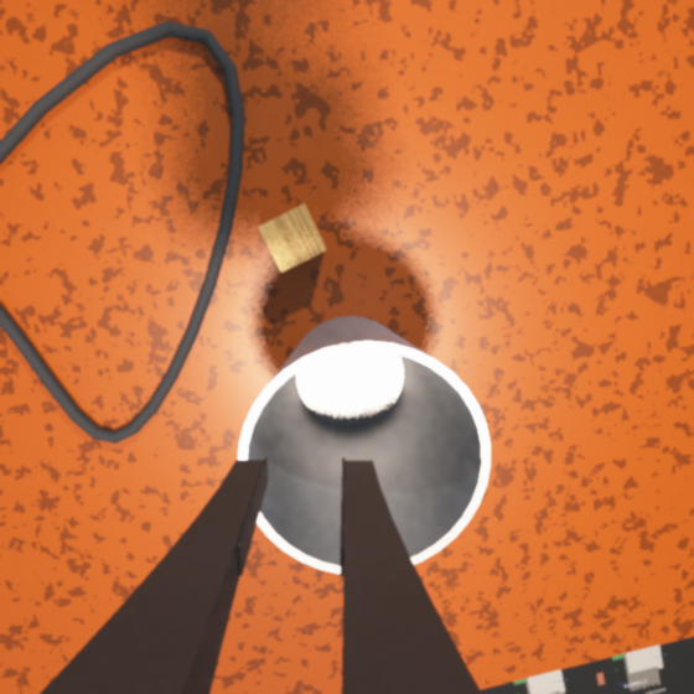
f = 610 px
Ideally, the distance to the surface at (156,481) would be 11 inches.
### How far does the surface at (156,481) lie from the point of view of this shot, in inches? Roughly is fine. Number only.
13

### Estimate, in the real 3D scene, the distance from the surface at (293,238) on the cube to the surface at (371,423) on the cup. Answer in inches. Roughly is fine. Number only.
4

